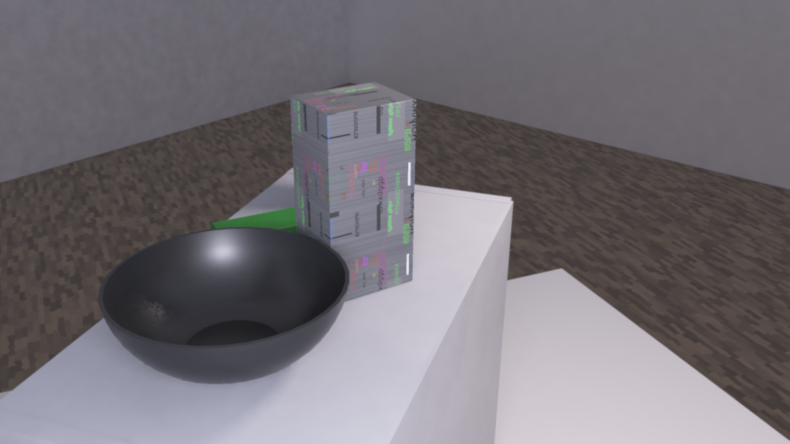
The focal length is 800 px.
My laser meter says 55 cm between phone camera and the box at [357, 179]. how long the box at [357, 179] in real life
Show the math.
Depth = 55.0 cm, as given
Endpoints: (352, 85), (362, 295)
Size in pixels = √((362 - 352)² + (295 - 85)²) = 210 px
Actual size = depth × size in pixels / focal length = 55.0 × 210 / 800 = 14.4 cm
